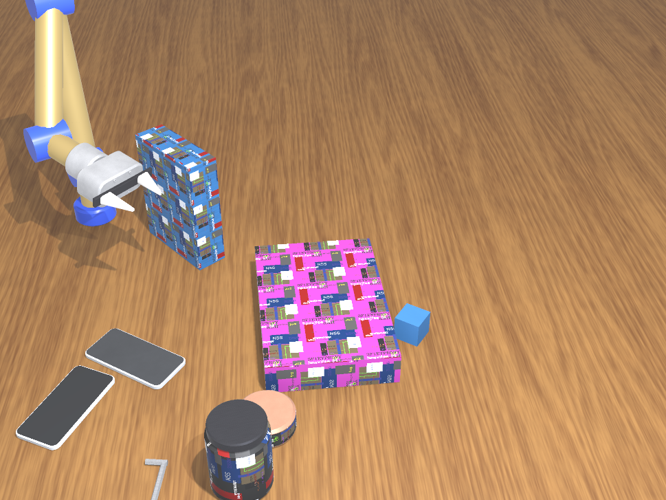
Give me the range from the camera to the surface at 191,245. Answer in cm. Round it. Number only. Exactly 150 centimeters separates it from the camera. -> 150
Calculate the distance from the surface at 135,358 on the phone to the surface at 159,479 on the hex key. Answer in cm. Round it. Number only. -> 24
